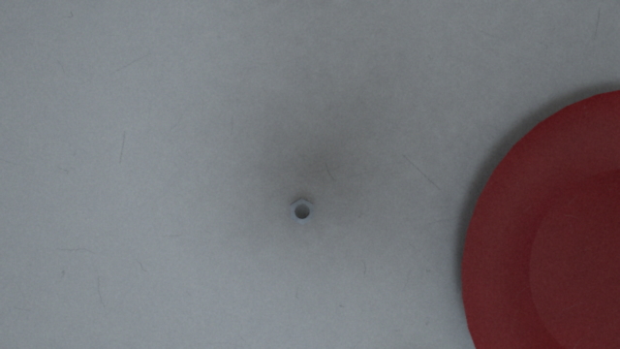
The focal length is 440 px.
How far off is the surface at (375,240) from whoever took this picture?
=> Maybe 24.9 cm.
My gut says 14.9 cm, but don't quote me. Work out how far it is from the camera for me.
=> 24.9 cm.
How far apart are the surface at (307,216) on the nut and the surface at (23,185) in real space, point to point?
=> That's roughly 15.7 cm.
